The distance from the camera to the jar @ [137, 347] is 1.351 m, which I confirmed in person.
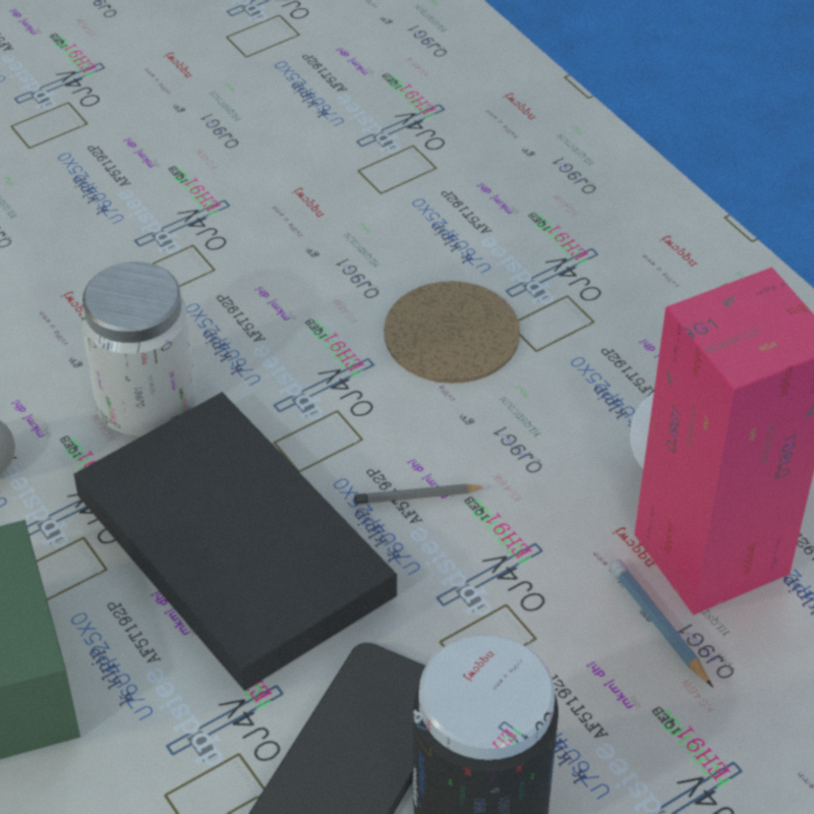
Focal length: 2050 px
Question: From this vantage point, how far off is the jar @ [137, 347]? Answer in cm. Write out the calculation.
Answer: Distance = 135.1 cm (your figure)
There's nothing to calculate: the depth is 135.1 cm.
